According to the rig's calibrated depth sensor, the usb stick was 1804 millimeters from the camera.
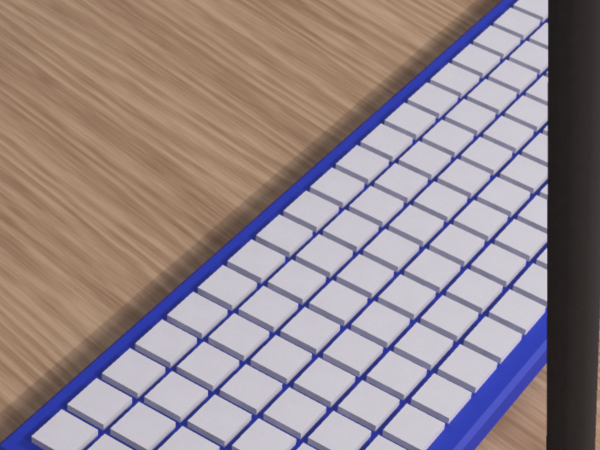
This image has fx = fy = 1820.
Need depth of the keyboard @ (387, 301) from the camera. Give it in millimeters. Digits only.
690
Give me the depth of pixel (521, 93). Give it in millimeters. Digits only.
802
